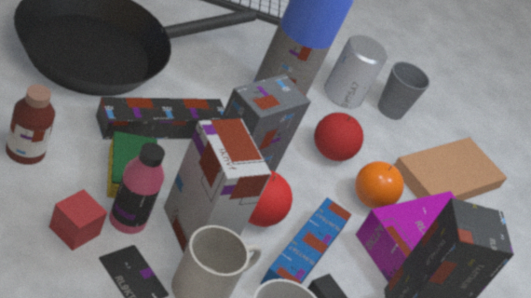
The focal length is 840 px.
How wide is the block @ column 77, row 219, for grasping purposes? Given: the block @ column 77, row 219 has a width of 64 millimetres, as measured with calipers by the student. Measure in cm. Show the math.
Actual span = 6.4 cm (as stated)
No estimate is needed, so the answer is 6.4 cm.
